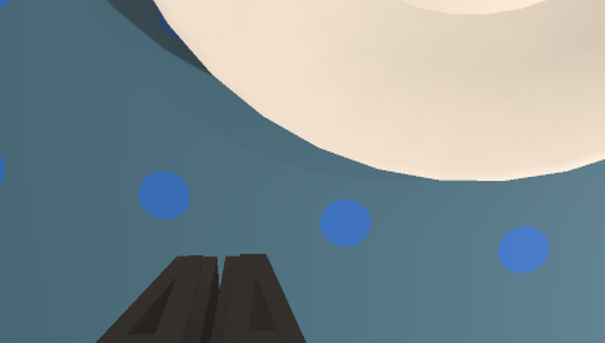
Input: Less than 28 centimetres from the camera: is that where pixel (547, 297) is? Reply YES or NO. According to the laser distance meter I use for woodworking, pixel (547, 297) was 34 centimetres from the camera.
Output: NO
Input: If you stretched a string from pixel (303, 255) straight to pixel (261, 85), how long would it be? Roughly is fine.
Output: 8 centimetres
